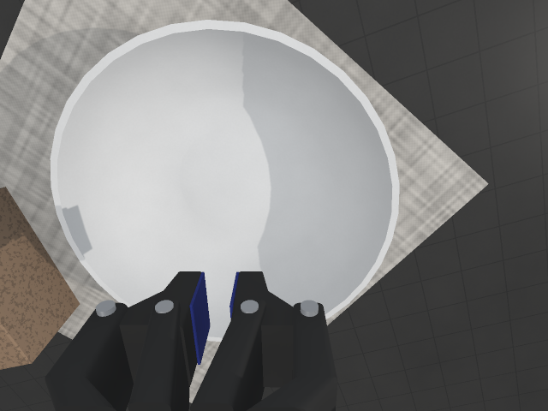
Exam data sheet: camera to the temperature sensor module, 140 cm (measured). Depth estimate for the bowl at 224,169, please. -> 18.9 cm.
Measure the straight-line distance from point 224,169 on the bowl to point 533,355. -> 24.5 cm.
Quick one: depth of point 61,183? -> 15.6 cm.
